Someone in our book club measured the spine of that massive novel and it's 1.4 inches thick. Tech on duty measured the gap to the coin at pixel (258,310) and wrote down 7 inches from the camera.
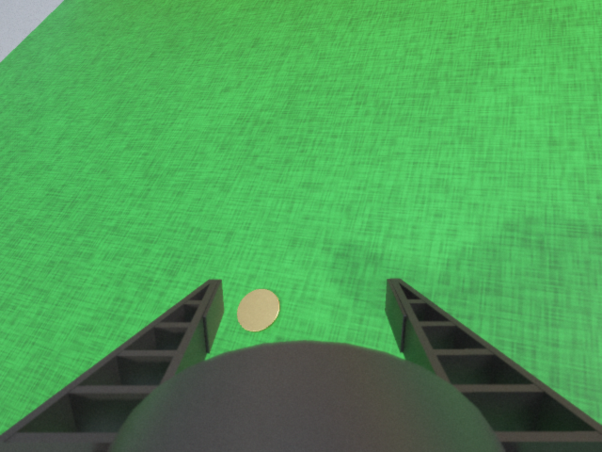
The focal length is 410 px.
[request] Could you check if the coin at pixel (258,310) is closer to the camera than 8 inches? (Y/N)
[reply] Y
